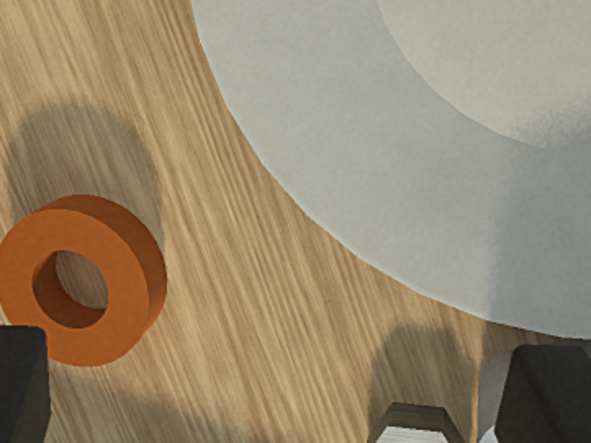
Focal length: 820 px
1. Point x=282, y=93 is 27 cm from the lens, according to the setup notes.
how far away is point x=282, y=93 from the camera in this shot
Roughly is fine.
27 cm.
